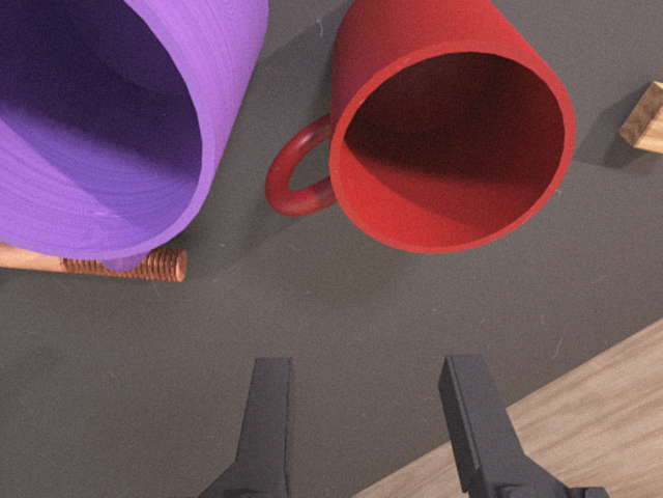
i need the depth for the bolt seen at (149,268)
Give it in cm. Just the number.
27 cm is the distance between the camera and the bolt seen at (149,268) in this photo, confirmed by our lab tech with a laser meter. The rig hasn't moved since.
27
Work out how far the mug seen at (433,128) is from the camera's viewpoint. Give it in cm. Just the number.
23
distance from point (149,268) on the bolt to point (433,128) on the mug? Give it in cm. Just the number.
17.4
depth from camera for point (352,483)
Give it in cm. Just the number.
51.4
